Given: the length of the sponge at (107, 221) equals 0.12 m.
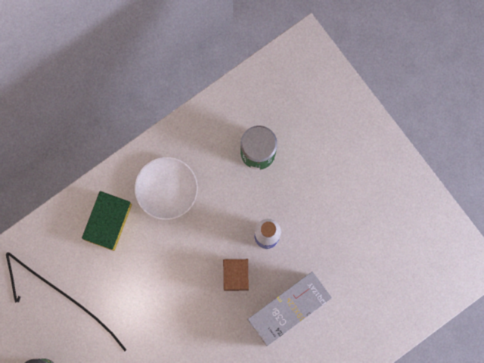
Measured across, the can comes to 0.08 m.
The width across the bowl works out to 0.15 m.
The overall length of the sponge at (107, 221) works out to 0.12 m.
